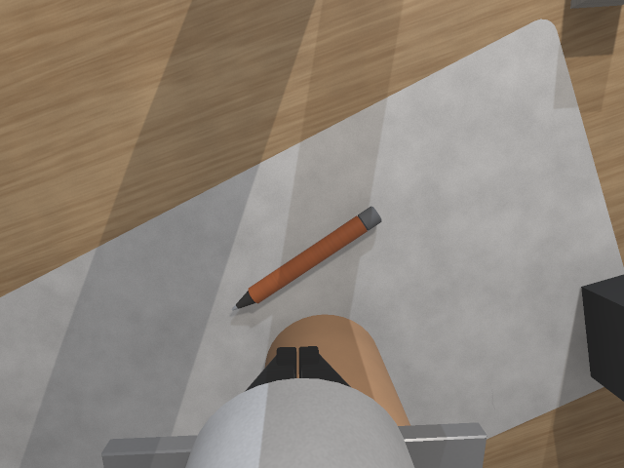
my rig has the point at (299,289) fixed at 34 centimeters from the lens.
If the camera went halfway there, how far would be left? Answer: Going by the figure you gave, it's 17 centimeters.
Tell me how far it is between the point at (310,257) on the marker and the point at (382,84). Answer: 17 centimeters
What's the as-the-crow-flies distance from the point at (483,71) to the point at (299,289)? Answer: 26 centimeters
